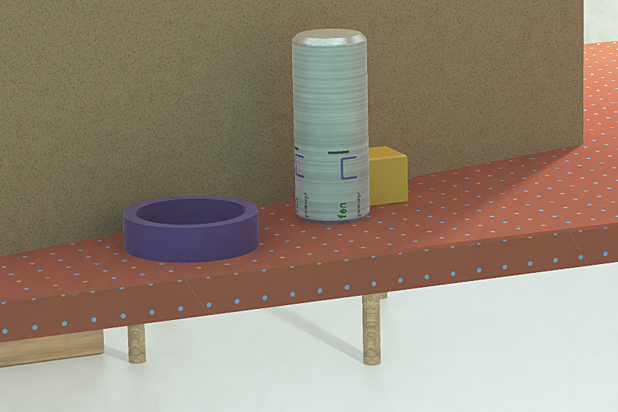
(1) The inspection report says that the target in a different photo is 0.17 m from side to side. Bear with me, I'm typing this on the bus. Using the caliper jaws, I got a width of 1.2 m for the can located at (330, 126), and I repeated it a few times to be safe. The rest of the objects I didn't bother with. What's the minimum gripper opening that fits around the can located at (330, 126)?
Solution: Roughly 0.05 m. The 1.2 m figure must have the wrong number or unit.
